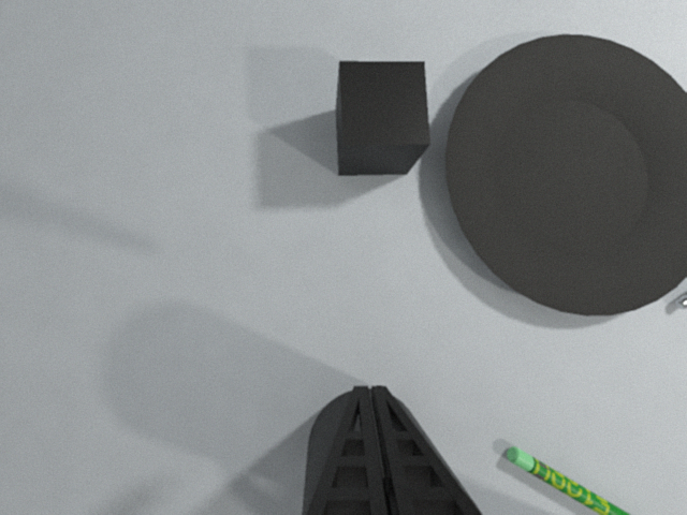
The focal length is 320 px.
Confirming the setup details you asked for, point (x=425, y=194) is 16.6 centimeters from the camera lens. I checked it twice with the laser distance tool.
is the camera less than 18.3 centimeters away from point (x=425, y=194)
Yes.
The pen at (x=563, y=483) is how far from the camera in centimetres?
15 centimeters.
